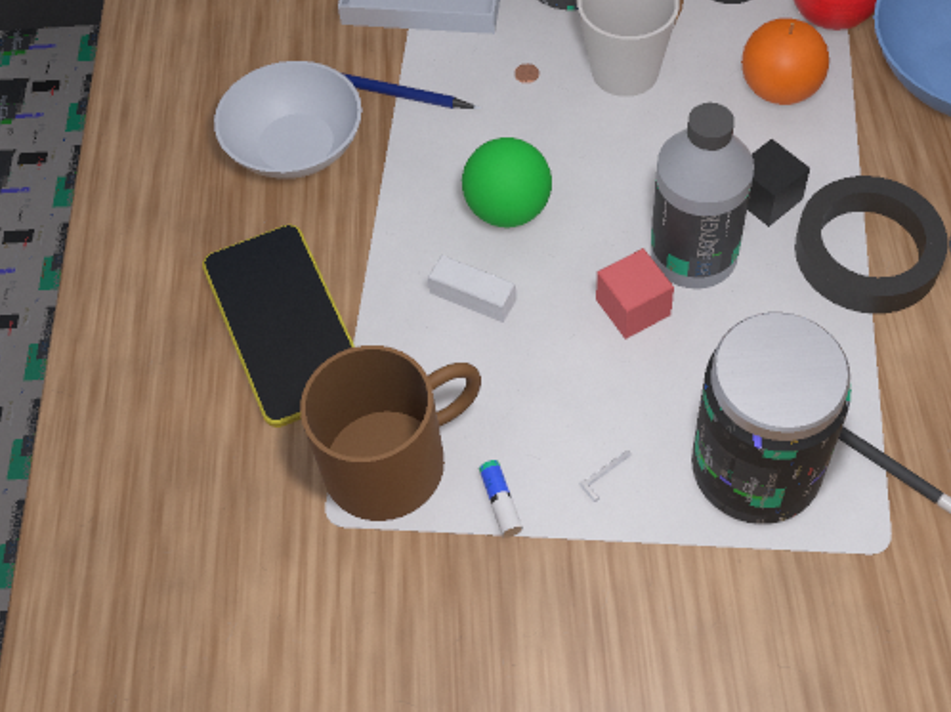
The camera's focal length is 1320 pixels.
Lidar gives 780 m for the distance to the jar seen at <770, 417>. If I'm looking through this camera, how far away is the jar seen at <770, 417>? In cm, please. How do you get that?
780 m can't be right, so I'll go by the picture.
Physical span ≈ 8.3 cm
Endpoints: (701, 395), (837, 440)
Apparent span = √((837 - 701)² + (440 - 395)²) = 143 px
Distance from the camera = focal length · physical span / apparent span = 1320 · 8.3 / 143 = 76.6 cm
